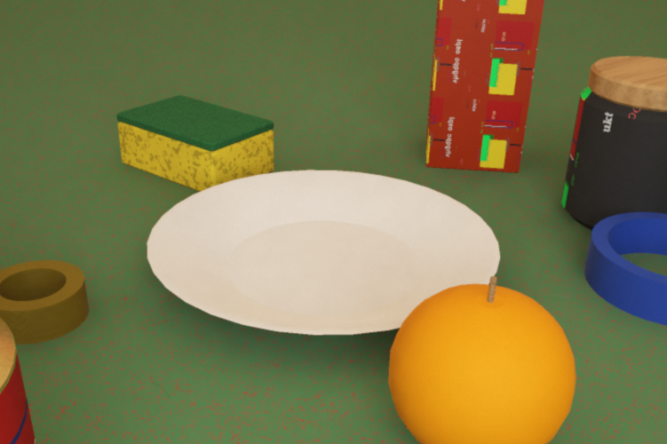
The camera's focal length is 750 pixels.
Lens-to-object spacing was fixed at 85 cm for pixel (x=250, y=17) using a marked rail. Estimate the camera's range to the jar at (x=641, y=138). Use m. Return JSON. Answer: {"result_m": 0.352}
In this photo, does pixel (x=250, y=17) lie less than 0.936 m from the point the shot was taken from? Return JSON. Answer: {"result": true}
